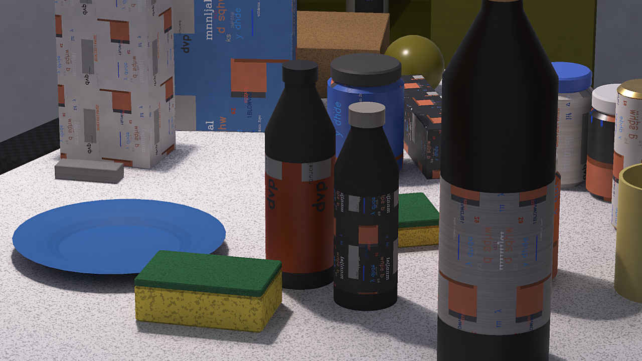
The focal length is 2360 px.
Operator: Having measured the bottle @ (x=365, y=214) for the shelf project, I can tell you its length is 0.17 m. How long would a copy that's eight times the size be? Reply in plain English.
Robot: That comes to 1.36 m.
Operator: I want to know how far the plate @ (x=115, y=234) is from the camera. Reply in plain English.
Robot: It's 2.07 m away.
